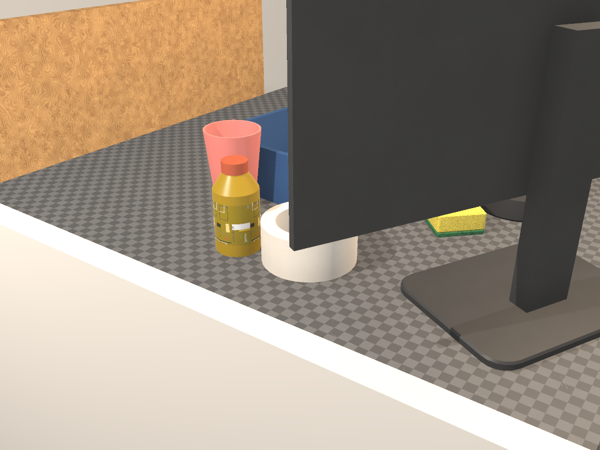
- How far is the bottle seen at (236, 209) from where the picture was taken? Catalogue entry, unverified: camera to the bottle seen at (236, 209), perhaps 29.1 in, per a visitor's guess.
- Around 28.7 in.
